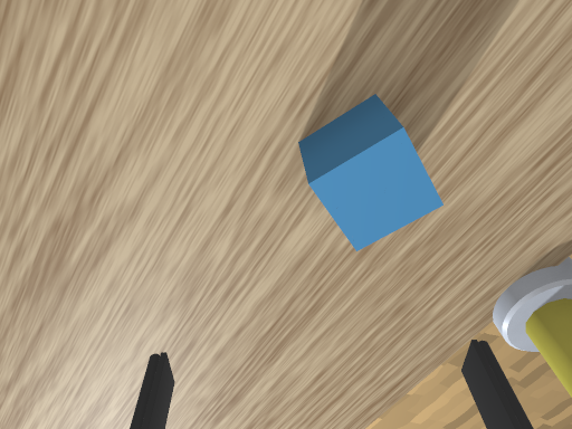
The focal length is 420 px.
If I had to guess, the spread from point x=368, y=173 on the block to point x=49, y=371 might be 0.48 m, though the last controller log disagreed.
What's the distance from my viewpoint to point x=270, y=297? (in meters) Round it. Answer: 0.36 m
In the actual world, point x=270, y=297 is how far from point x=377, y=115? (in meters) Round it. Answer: 0.18 m
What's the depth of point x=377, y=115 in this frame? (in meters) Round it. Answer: 0.24 m
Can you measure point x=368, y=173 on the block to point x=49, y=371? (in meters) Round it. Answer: 0.35 m
